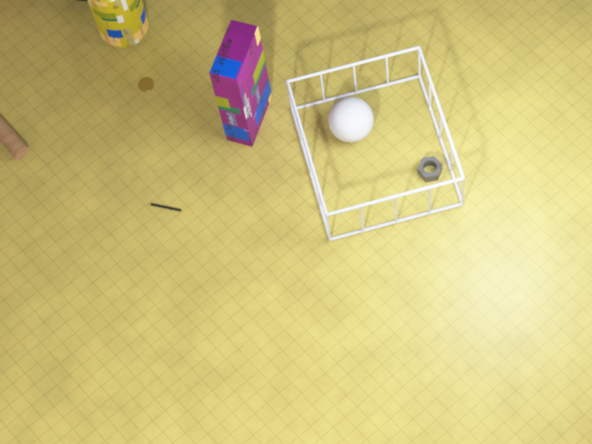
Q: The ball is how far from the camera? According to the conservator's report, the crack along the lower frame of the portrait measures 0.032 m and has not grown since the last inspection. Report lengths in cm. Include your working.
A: Actual span ≈ 6.5 cm
Edge pixels: (328, 119), (373, 119)
Span in the image = 373 − 328 = 45 px
Focal length ≈ 1560 px
Depth = focal length × actual span / span in the image = 1560 × 6.5 / 45 = 225.3 cm
